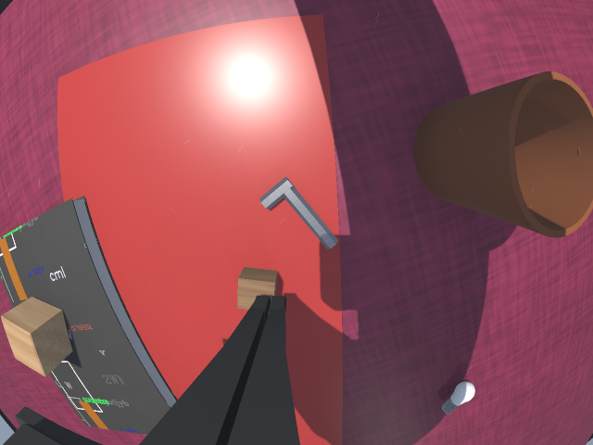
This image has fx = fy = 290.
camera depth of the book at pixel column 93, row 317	17.5 centimeters
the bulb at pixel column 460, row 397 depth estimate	18.8 centimeters
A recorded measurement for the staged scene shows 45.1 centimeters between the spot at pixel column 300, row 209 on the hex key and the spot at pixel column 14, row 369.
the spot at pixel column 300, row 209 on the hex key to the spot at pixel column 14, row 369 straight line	45.1 centimeters
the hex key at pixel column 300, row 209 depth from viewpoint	16.2 centimeters
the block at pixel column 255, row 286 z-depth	16.1 centimeters
